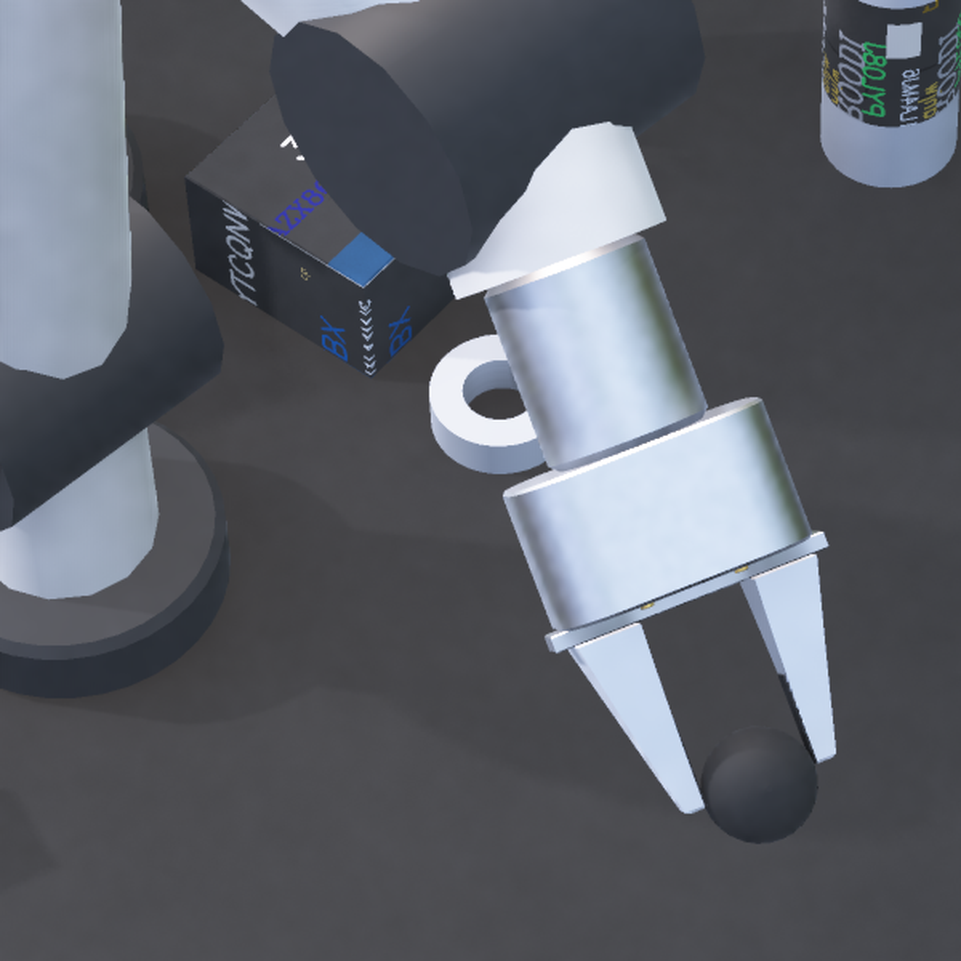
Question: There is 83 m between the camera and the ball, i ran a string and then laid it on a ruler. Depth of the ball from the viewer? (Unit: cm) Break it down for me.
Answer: 83 m can't be right, so I'll go by the picture.
Real span ~ 3.8 cm
Opposite edges: (705, 798), (815, 770)
Span in the image = sqrt((815 - 705)**2 + (798 - 770)**2) = 114 px
Focal length ~ 5180 px
Depth = focal length * real span / span in the image = 5180 * 3.8 / 114 = 172.7 cm
